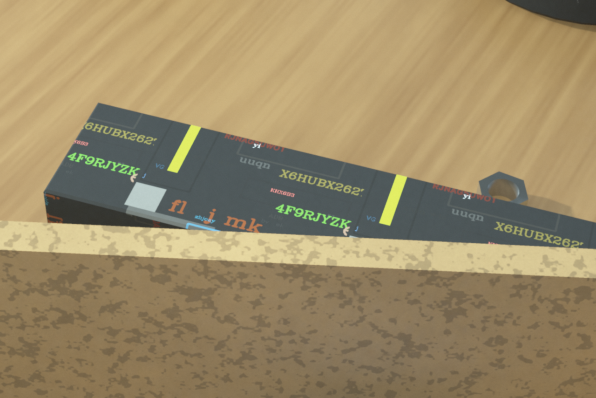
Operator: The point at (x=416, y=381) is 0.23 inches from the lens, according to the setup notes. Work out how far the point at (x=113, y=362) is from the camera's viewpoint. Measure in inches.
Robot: About 15.3 inches
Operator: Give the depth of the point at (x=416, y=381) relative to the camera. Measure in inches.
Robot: About 15.4 inches, going by the photo. Is 0.23 inches a typo?
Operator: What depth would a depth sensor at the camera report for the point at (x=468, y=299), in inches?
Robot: About 14.3 inches
